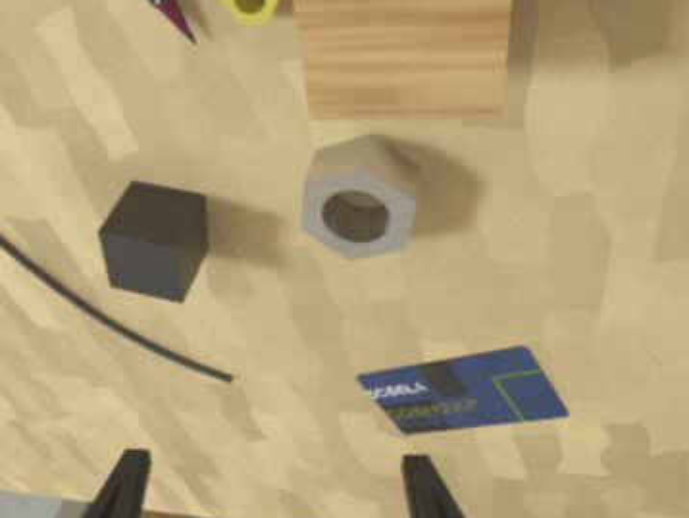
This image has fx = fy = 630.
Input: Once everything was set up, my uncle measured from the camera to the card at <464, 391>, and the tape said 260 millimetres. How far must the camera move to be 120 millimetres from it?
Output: 140 millimetres
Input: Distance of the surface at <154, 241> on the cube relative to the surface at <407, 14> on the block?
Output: 110 millimetres
